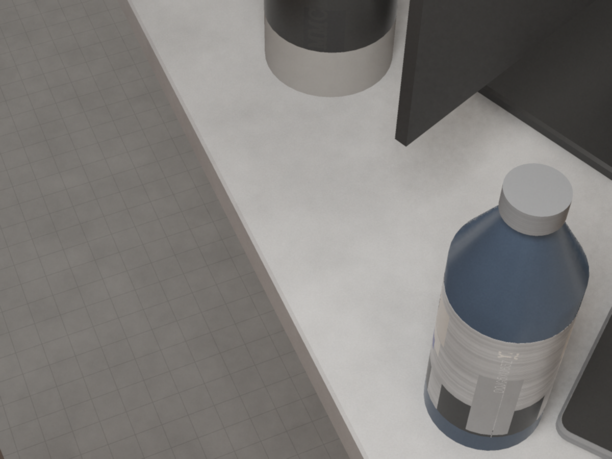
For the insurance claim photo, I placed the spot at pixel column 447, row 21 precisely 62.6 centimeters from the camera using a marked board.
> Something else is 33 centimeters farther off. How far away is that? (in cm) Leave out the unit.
95.6
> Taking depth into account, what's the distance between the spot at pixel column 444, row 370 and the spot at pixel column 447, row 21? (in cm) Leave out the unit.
19.1
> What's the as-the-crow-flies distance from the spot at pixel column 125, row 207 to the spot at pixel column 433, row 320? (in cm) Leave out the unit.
116.8
